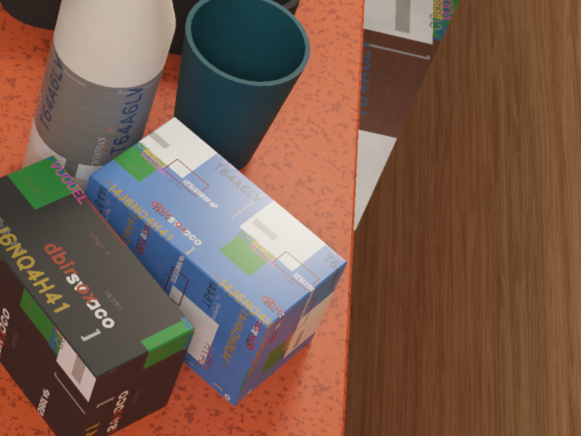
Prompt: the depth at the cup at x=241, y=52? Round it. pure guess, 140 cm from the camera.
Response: about 115 cm

